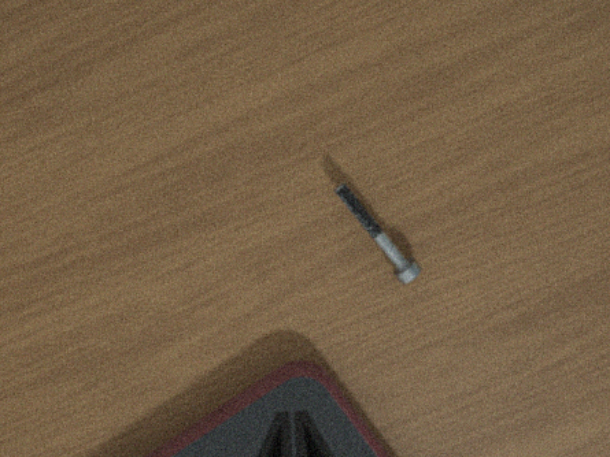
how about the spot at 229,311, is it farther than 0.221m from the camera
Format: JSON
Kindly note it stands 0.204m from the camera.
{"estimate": false}
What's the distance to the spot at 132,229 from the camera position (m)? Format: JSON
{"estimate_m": 0.196}
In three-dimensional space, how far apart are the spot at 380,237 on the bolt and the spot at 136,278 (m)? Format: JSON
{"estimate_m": 0.069}
